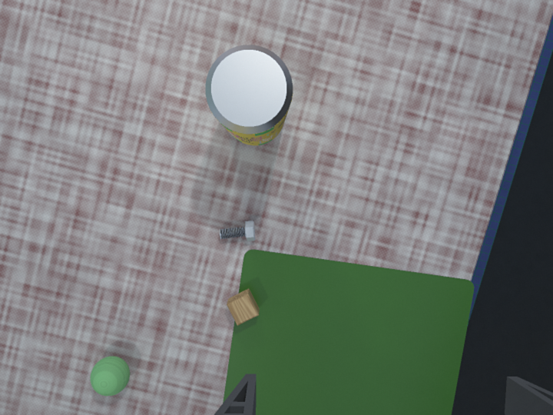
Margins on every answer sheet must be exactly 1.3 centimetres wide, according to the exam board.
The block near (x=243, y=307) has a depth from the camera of 39.6 centimetres.
